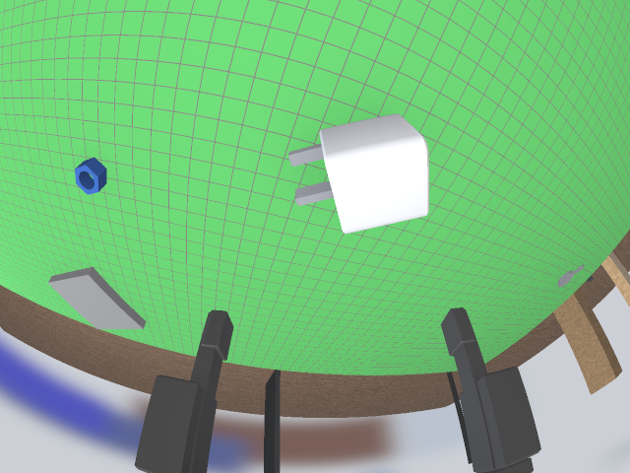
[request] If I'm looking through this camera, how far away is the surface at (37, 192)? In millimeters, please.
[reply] 129
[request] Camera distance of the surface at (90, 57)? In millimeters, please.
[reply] 83
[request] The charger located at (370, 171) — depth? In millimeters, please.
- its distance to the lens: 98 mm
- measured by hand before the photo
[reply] 98
